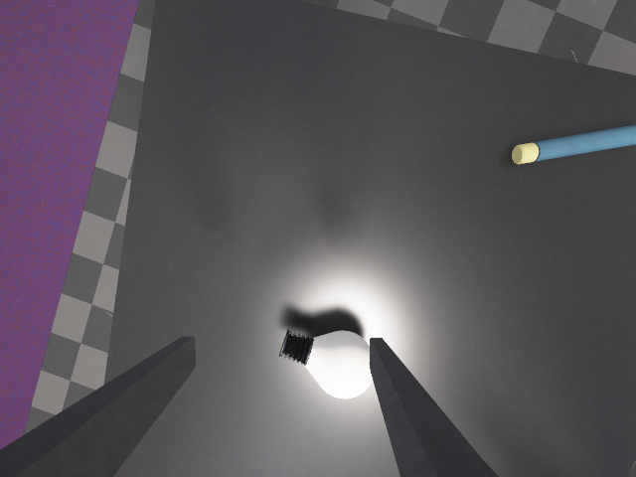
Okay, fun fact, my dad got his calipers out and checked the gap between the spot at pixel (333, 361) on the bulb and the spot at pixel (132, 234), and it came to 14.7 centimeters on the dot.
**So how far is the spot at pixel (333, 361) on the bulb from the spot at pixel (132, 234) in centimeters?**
14.7

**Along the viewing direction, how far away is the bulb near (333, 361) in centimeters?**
15

